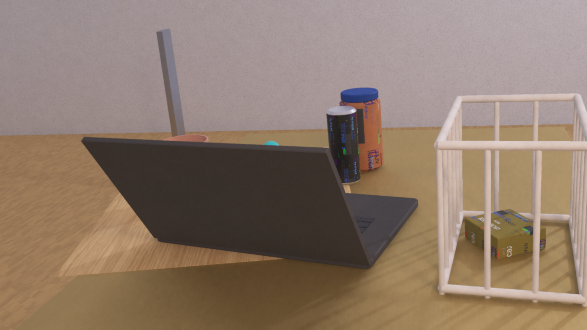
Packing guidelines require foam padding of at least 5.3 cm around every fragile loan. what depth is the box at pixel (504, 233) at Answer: Roughly 82.3 cm.
